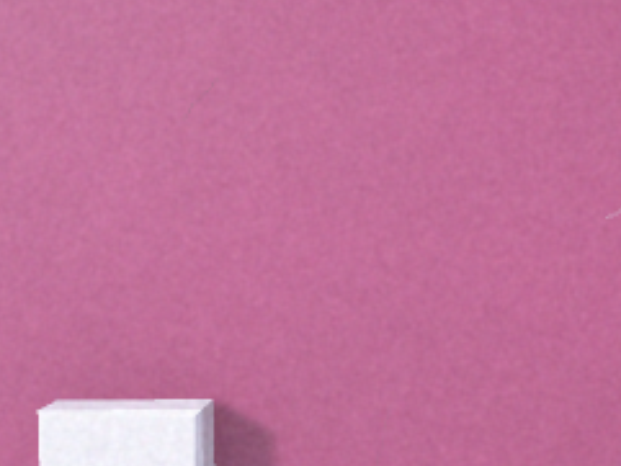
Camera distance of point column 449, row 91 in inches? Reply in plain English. About 6.9 inches.
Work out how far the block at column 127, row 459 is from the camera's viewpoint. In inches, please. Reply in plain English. Maybe 6.8 inches.
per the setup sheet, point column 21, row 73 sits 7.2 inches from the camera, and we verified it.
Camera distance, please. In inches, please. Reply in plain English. That's given as 7.2 inches.
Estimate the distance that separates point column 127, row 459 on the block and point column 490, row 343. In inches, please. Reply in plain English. 2.4 inches
